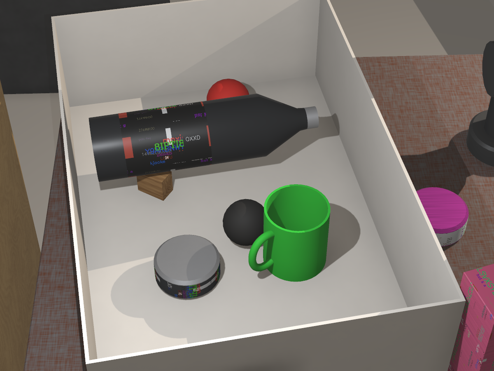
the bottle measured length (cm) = 31.1
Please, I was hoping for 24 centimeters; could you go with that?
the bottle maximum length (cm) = 31.1
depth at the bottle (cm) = 128.2
